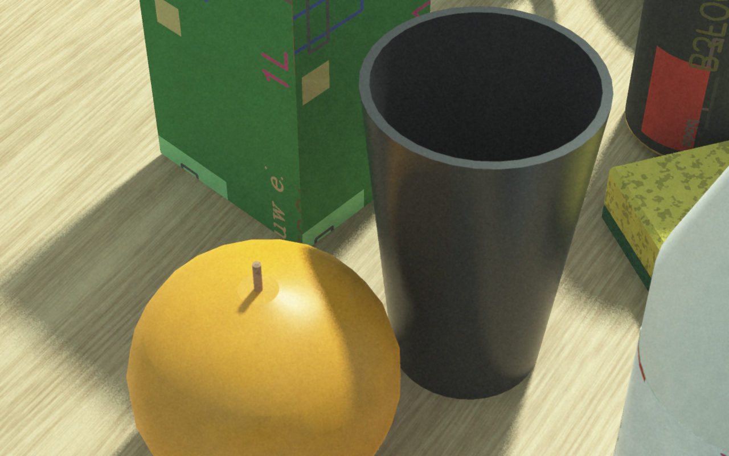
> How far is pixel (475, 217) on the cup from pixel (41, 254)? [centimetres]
18.9
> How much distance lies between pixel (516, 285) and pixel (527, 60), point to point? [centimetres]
6.9
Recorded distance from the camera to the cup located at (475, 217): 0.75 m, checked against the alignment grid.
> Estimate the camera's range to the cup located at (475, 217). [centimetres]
75
